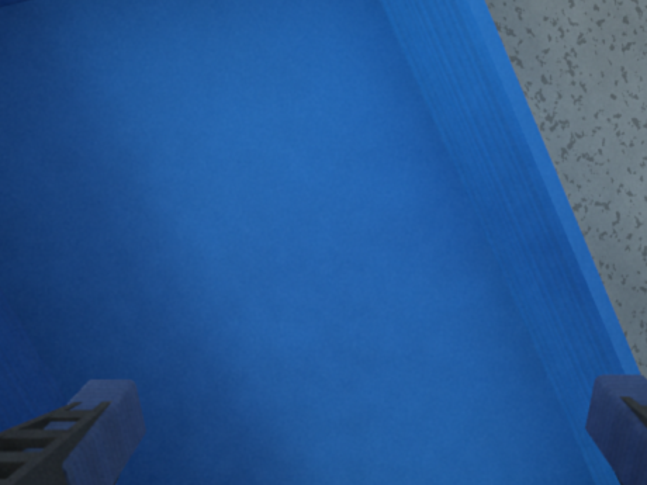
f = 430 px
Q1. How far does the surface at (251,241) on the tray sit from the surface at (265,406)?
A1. 5.1 cm

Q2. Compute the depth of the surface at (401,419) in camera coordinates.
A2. 14.5 cm

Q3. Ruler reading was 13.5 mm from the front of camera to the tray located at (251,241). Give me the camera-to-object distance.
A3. Roughly 13.5 cm. The 13.5 mm figure must have the wrong number or unit.

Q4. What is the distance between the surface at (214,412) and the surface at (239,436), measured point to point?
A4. 1.1 cm

